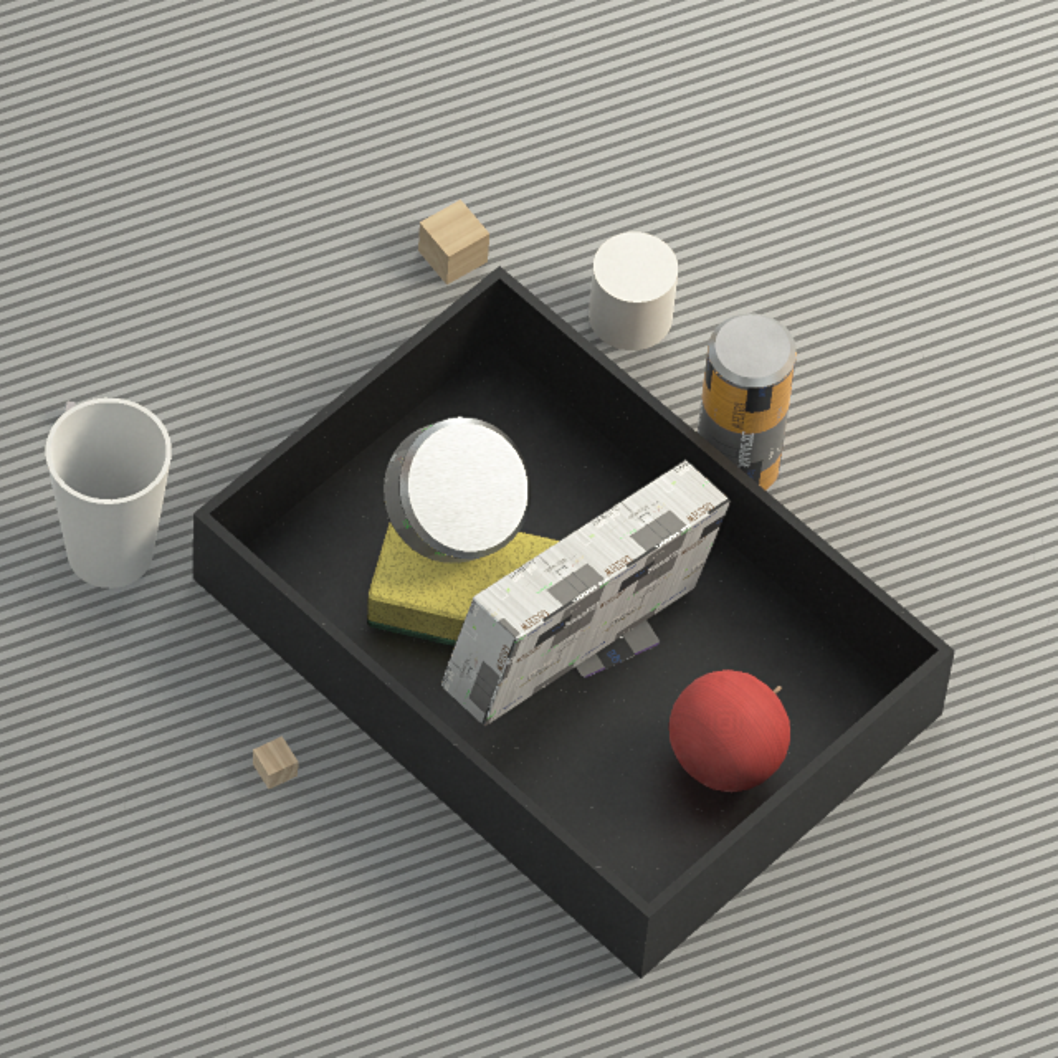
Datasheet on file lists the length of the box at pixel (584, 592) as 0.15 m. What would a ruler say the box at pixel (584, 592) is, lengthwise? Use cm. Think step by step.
Actual span ≈ 15.0 cm, as given
So the length is 15.0 cm.
